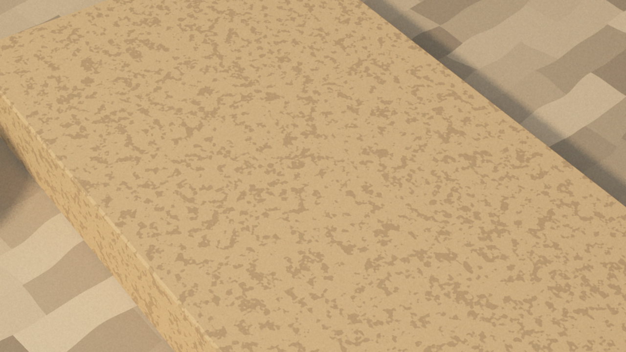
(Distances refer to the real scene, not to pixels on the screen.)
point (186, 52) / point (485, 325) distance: 0.154 meters.
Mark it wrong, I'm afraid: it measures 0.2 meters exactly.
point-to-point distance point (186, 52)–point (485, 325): 0.2 meters.
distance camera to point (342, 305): 0.41 meters.
